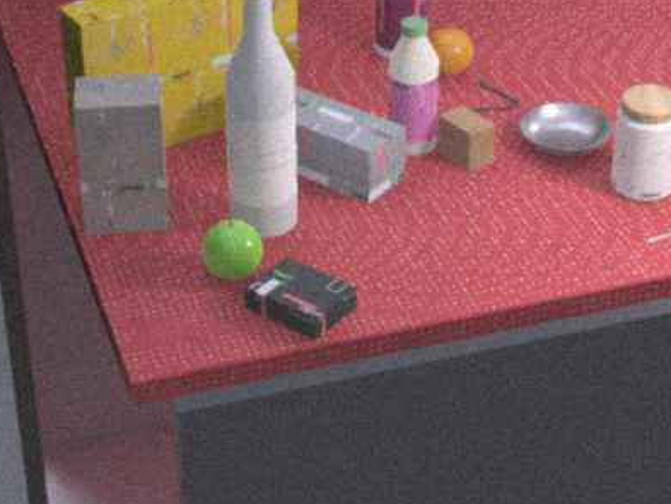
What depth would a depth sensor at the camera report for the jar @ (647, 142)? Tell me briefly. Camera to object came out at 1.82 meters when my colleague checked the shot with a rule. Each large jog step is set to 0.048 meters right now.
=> The depth at the jar @ (647, 142) is 1.82 meters.
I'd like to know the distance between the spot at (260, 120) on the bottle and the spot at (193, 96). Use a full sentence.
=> In the real scene, the spot at (260, 120) on the bottle and the spot at (193, 96) are separated by 0.22 meters, point to point.
